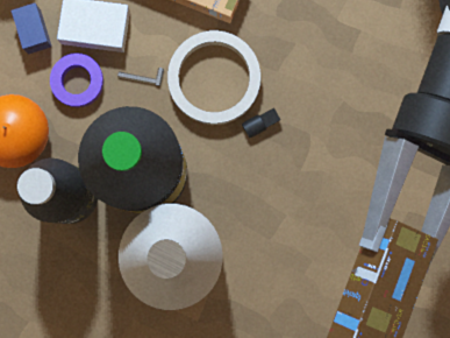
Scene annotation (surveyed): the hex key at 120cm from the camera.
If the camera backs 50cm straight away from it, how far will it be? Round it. 170cm.
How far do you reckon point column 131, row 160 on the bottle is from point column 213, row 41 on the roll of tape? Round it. Around 33cm.
